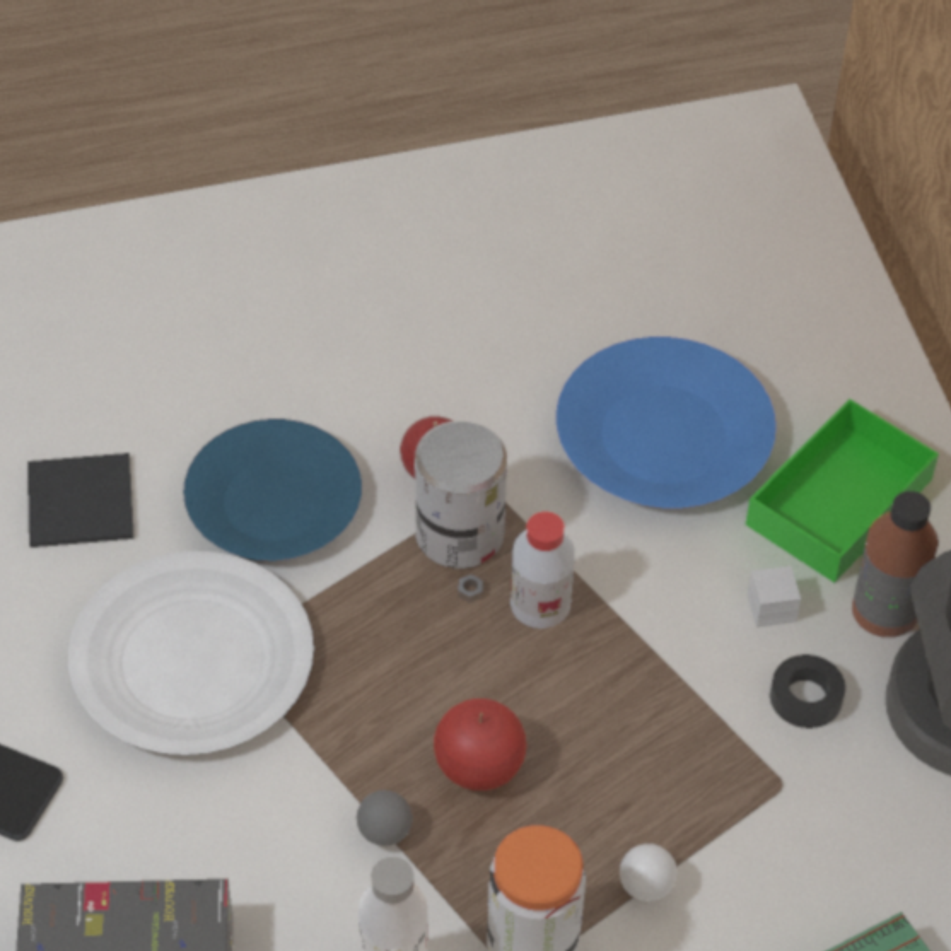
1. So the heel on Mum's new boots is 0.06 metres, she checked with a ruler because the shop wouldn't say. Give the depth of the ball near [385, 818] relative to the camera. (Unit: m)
1.95 metres
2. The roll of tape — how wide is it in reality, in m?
0.06 metres
